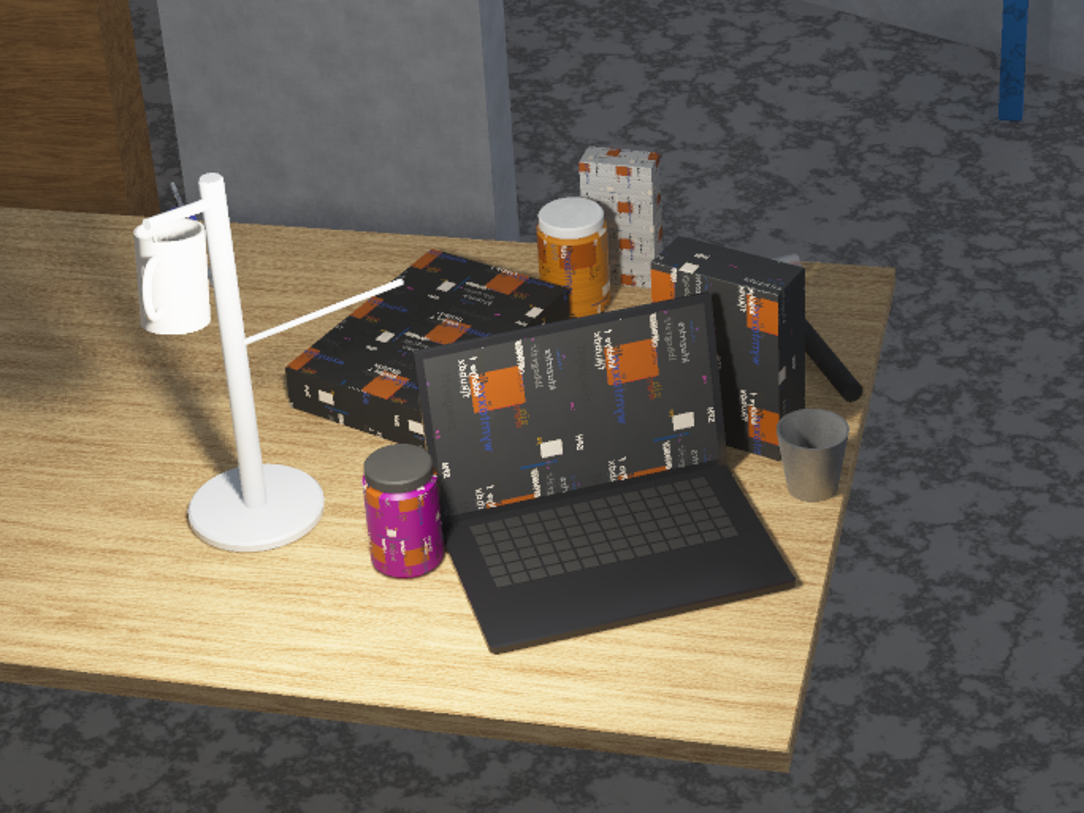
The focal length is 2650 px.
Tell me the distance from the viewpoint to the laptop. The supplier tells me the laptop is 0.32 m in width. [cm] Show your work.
True size ≈ 32.0 cm (given)
Edge pixels: (439, 506), (724, 442)
Size in pixels = sqrt((724 - 439)^2 + (506 - 442)^2) = 292 px
Depth = focal length * true size / size in pixels = 2650 * 32.0 / 292 = 290.4 cm
